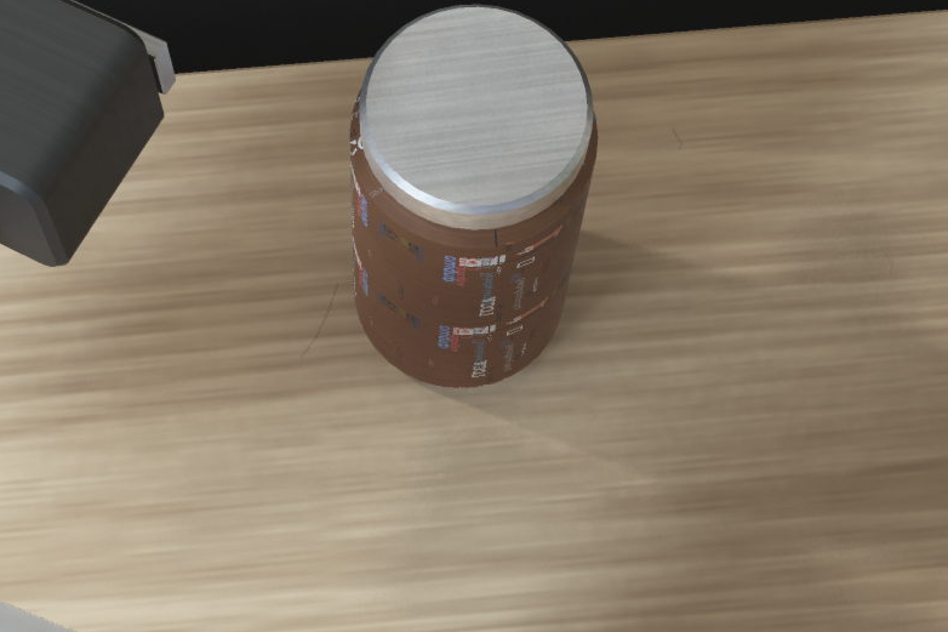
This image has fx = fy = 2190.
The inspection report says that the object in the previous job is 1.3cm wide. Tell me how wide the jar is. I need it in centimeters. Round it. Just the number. 7
